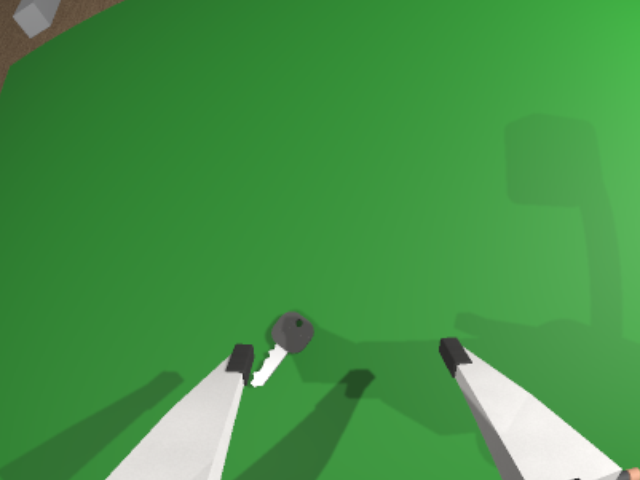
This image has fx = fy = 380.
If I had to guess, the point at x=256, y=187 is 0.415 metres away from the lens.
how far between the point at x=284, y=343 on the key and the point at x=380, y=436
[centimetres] 6.8
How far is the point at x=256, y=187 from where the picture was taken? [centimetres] 22.4
